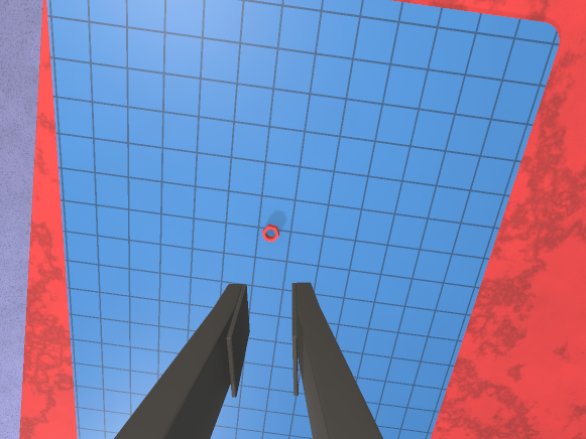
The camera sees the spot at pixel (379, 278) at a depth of 22.2 centimetres.
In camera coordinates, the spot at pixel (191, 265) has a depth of 22.4 centimetres.
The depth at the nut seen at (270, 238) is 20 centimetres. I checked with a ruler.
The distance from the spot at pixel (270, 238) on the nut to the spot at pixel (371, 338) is 9.7 centimetres.
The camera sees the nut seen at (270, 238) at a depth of 20 centimetres.
